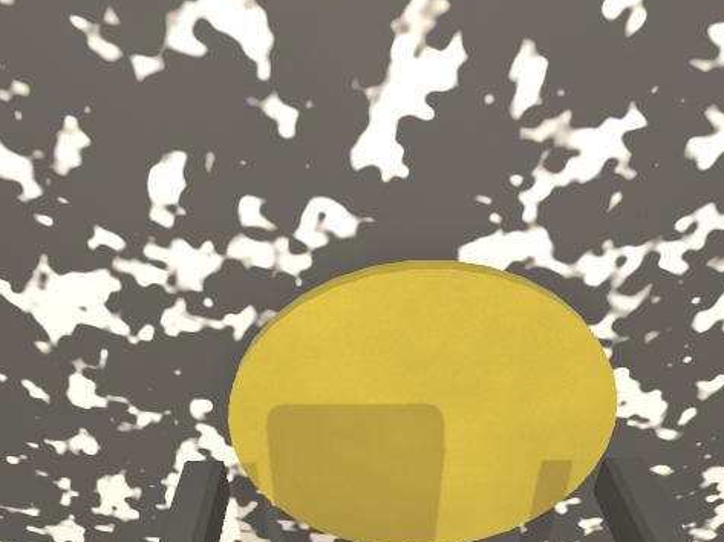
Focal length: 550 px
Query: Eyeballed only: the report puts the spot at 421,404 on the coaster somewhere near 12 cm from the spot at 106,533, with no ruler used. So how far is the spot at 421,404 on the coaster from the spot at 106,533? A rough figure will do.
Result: approx. 11 cm
